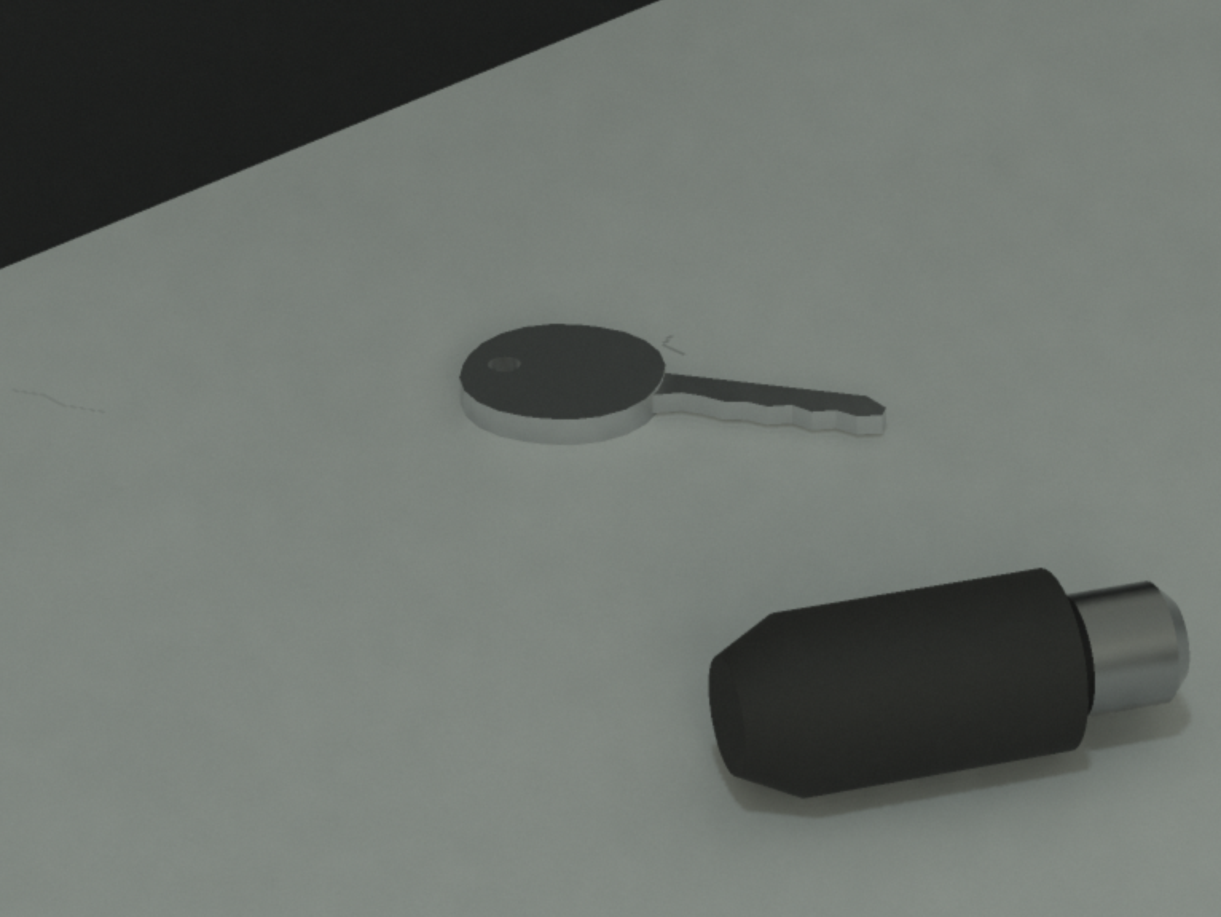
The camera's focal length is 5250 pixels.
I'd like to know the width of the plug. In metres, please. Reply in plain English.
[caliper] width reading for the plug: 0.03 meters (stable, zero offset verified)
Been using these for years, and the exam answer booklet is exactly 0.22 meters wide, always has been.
0.03 meters
